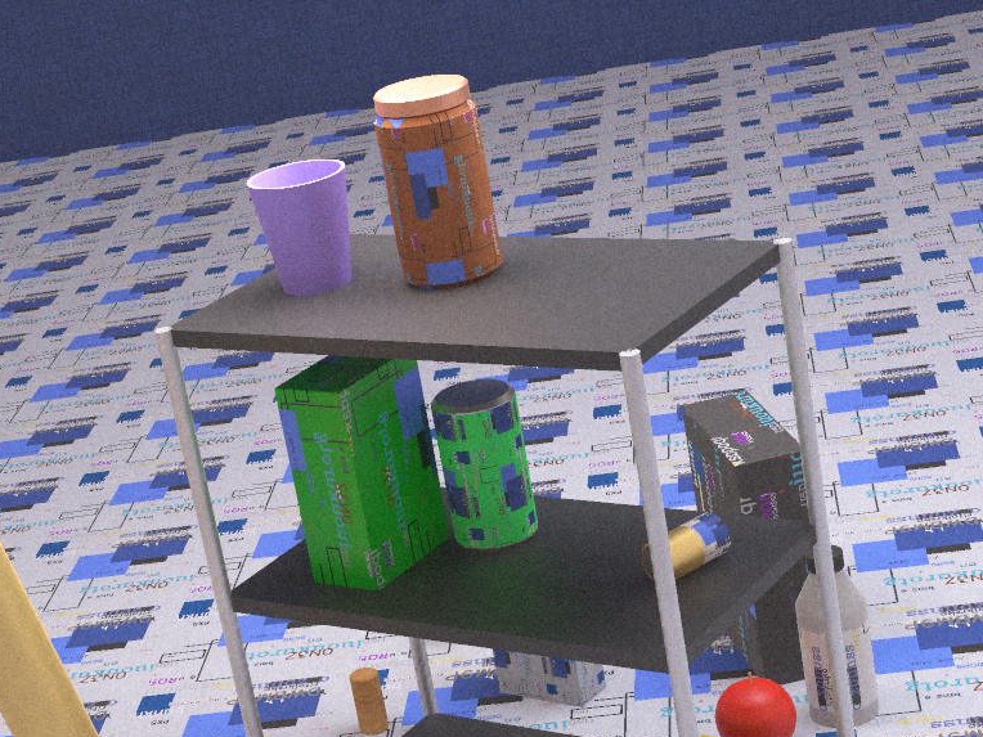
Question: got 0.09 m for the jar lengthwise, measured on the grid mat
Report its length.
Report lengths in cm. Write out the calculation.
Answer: Actual size = 9.0 cm (from the question)
Answer: 9.0 cm
